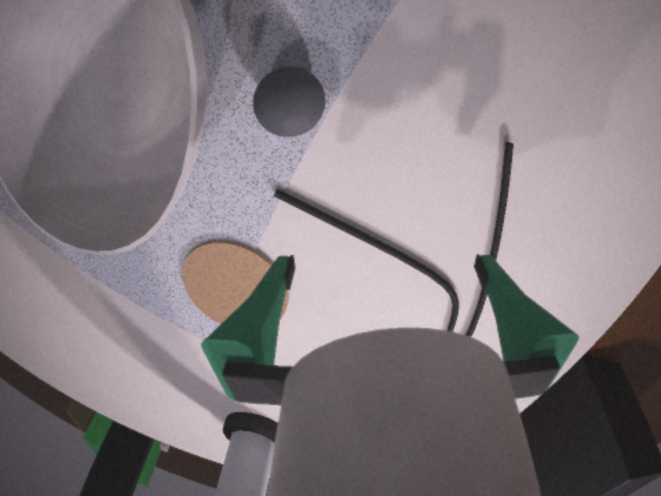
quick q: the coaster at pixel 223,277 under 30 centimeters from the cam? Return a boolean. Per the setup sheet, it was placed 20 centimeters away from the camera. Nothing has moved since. true
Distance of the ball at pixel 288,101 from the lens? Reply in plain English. 12 centimeters.
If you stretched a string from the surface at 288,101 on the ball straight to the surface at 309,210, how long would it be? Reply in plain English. I get 6 centimeters.
